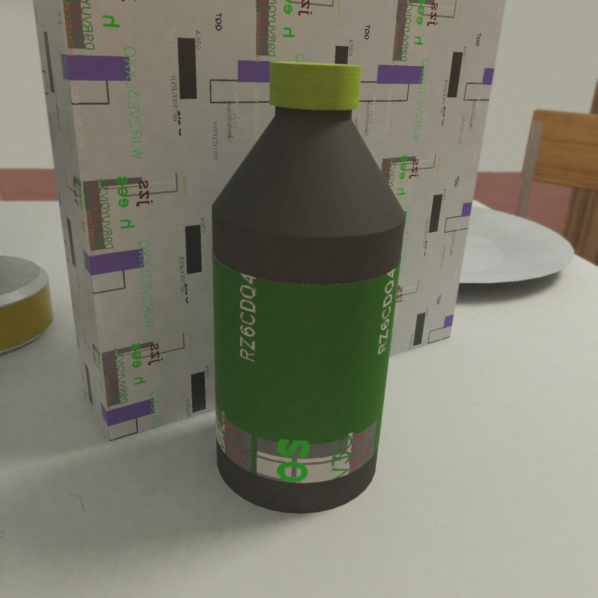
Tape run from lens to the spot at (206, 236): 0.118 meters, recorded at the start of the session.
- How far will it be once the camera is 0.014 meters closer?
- That would be 0.104 meters.
